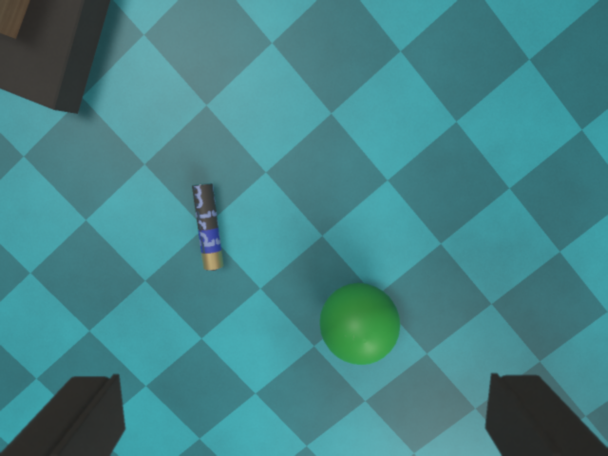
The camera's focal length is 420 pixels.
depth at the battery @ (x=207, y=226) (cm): 21.1
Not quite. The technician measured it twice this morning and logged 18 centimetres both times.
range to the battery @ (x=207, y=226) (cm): 18
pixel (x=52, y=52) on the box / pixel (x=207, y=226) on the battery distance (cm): 8.8
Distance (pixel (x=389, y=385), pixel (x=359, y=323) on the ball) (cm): 5.9
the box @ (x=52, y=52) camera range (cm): 15.9
